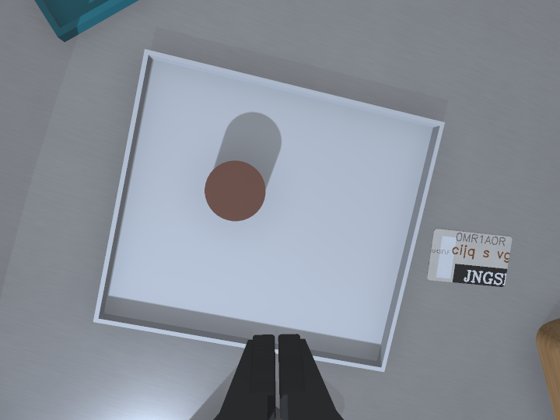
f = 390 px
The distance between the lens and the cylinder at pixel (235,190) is 35 centimetres.
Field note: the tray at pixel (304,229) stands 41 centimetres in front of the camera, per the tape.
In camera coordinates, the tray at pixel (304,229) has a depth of 41 centimetres.
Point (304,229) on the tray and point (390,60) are 20 centimetres apart.
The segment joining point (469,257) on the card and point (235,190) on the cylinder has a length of 27 centimetres.
